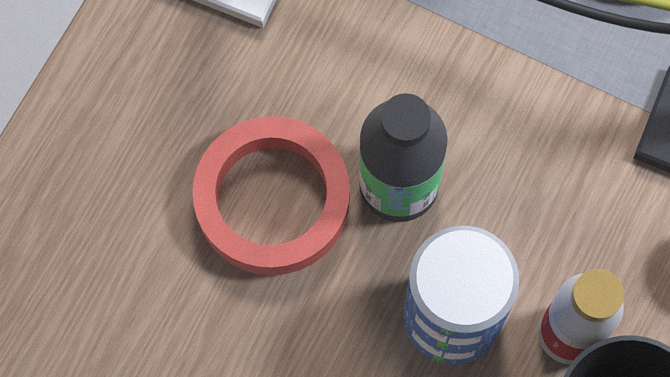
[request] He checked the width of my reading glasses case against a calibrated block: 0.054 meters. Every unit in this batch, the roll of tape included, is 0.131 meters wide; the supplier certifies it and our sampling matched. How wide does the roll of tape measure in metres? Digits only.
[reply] 0.131
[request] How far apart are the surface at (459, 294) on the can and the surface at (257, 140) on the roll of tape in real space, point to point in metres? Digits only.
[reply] 0.258
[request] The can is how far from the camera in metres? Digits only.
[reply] 1.109
